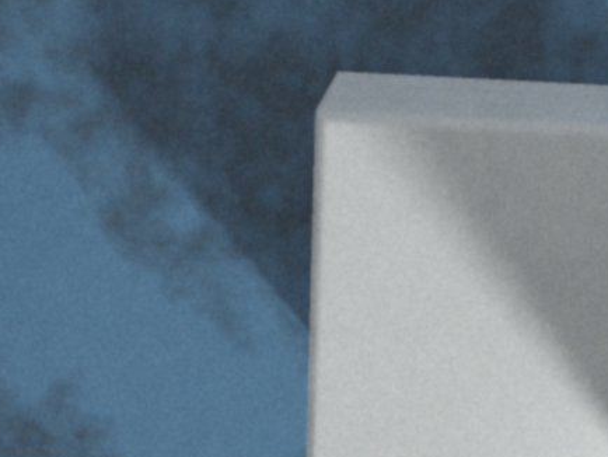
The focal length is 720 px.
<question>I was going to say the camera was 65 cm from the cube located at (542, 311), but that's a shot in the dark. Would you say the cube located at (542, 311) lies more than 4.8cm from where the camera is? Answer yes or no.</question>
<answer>Yes.</answer>
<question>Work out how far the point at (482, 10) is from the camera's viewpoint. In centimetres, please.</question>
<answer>10.9cm.</answer>
